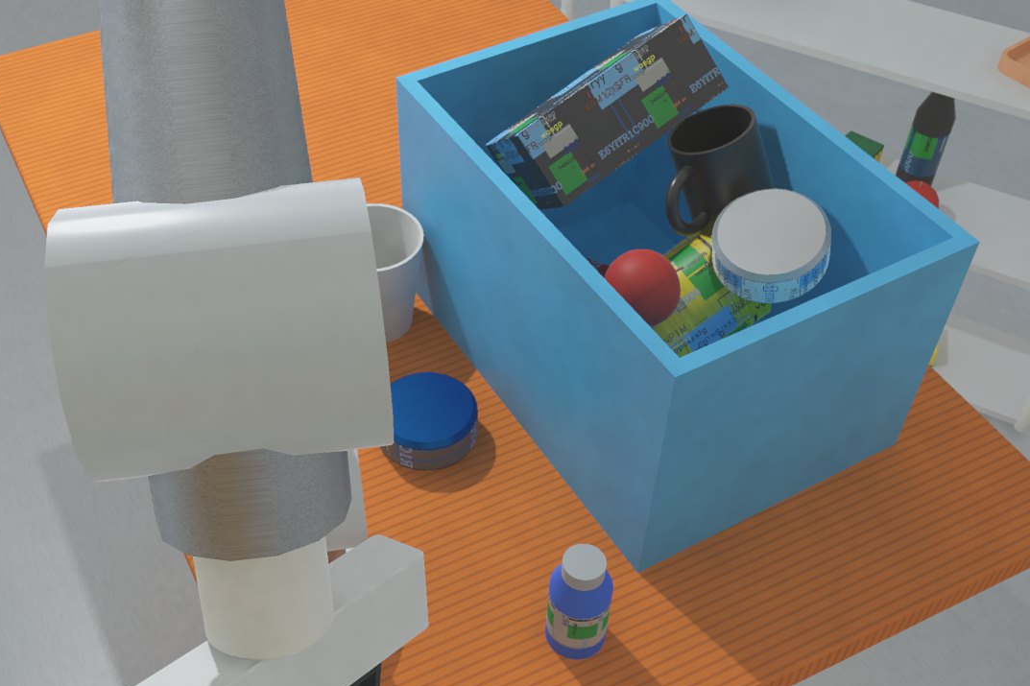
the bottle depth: 83.5 cm
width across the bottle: 4.2 cm
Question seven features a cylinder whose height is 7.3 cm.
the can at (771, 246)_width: 8.3 cm
